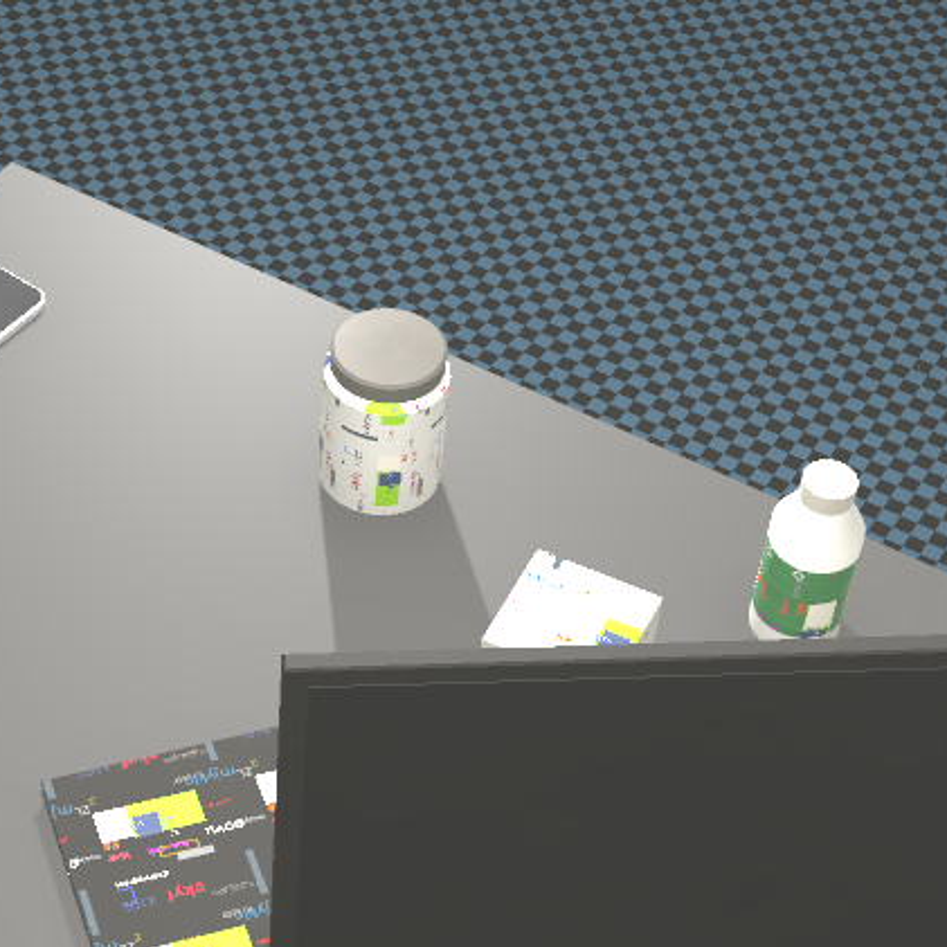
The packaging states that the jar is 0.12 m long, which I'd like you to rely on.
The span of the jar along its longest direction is 0.12 m.
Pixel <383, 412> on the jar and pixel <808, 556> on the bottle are 0.25 m apart.
